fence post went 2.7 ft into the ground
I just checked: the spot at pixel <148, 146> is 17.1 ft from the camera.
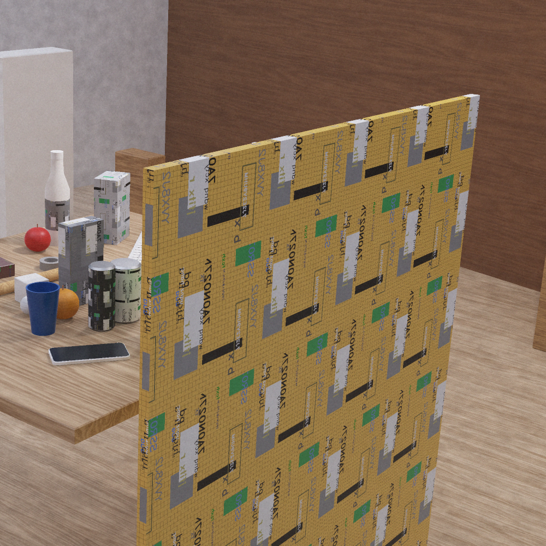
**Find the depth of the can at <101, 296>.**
5.7 ft.

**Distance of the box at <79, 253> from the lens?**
6.1 ft.

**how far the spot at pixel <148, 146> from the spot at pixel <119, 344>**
11.8 ft.

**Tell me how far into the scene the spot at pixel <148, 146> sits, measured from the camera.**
17.1 ft.

